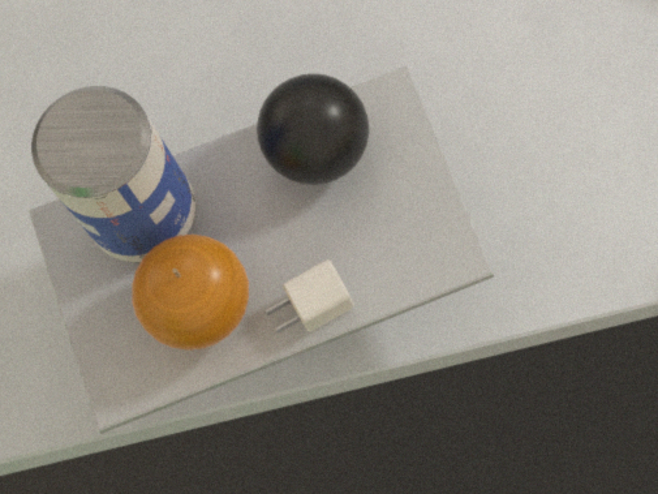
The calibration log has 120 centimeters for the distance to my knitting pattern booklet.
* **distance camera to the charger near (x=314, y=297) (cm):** 110.5
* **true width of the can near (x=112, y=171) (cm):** 6.3
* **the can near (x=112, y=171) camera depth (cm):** 103.2
